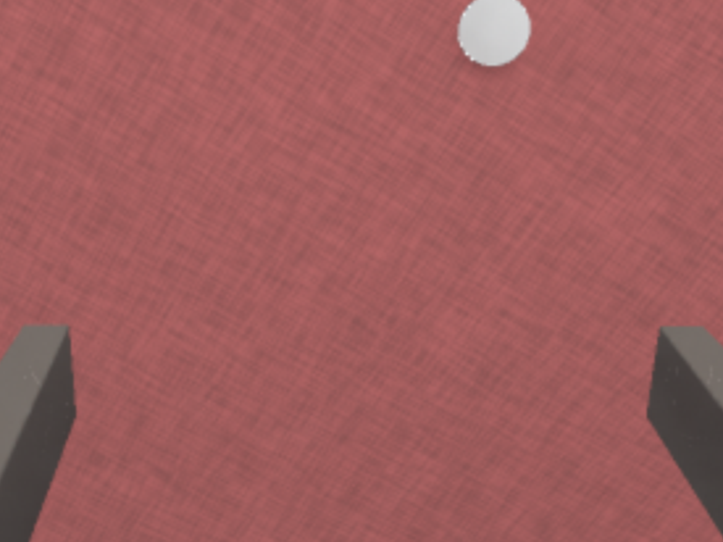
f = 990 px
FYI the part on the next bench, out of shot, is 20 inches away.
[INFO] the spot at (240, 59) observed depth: 12.5 inches.
